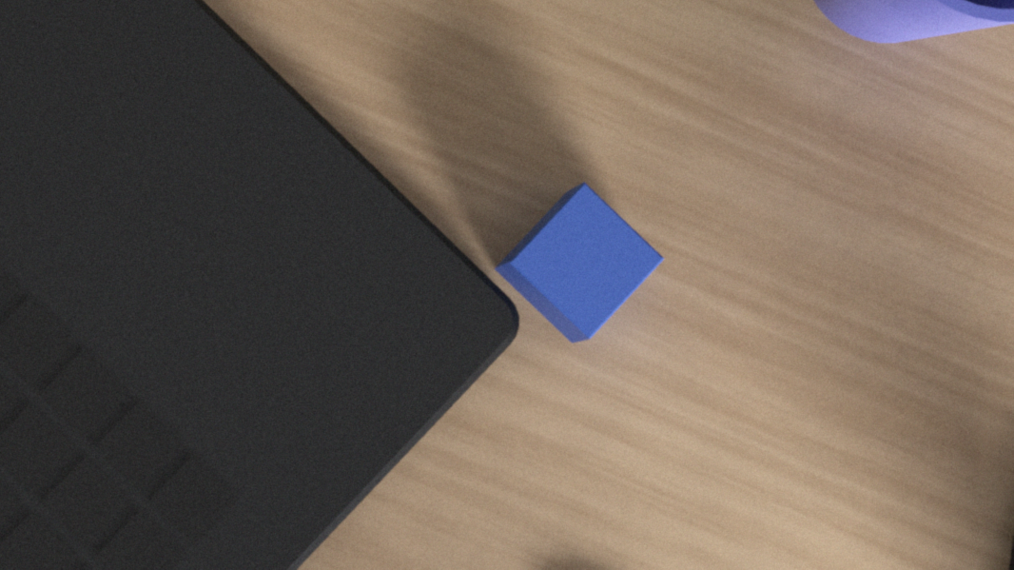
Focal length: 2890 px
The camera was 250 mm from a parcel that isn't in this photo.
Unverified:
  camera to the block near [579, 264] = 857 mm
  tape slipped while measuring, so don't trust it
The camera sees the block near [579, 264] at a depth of 725 mm.
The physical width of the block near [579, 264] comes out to 32 mm.
